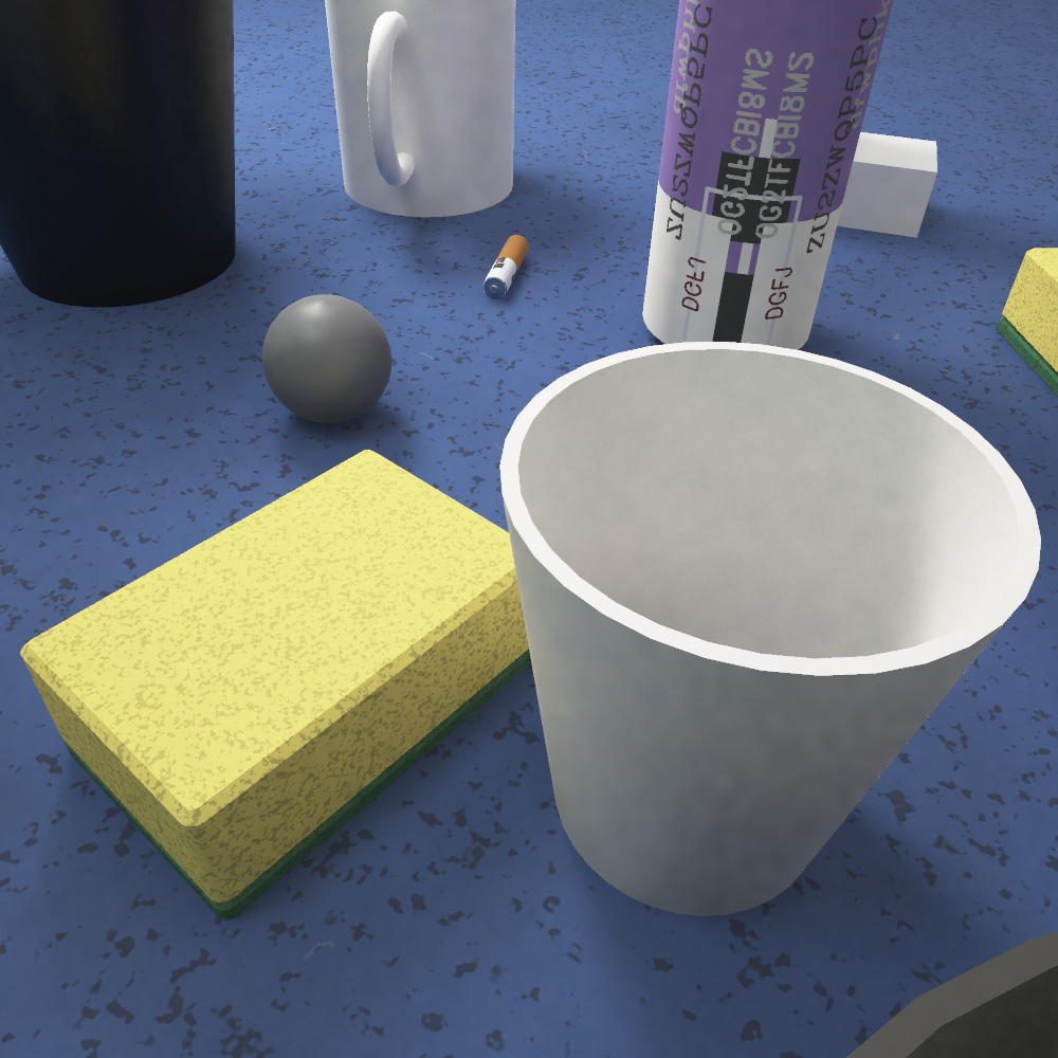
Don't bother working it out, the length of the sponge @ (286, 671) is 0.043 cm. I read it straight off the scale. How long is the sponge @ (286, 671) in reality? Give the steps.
0.043 cm can't be right, so I'll go by the picture.
Depth: about 21.7 cm
Edges: (110, 798), (455, 501)
Apparent span = sqrt((455 - 110)^2 + (798 - 501)^2) = 455 px
Focal length: about 930 px
Physical span = depth * apparent span / focal length = 21.7 * 455 / 930 = 10.6 cm
